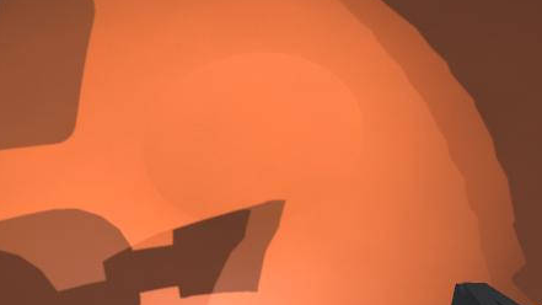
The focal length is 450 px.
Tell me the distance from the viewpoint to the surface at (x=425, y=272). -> about 16.7 centimeters
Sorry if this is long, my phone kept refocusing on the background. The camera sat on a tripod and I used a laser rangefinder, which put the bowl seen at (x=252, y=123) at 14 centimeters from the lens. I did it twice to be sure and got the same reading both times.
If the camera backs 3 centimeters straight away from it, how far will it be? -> 17 centimeters
